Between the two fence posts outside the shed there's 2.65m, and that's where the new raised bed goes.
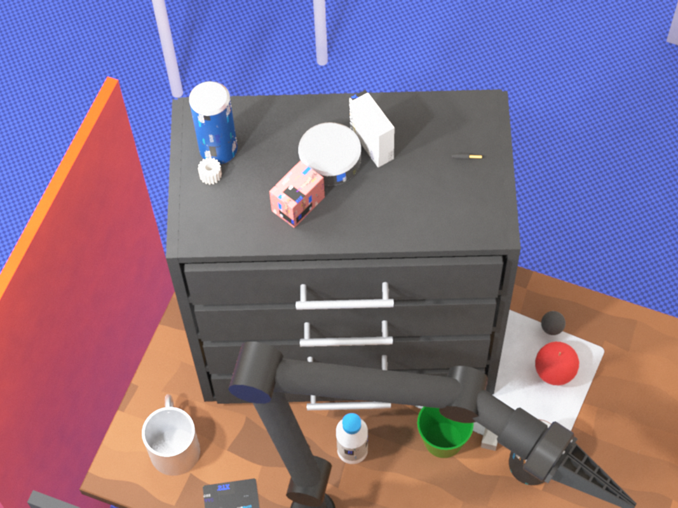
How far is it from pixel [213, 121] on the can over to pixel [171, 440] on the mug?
~0.67m
